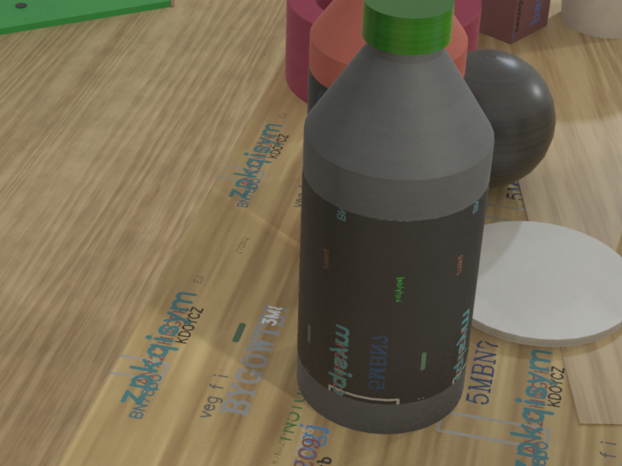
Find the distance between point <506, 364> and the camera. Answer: ~529 millimeters
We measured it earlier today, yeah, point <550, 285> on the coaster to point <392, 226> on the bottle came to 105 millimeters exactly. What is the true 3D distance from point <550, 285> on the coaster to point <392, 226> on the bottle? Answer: 105 millimeters
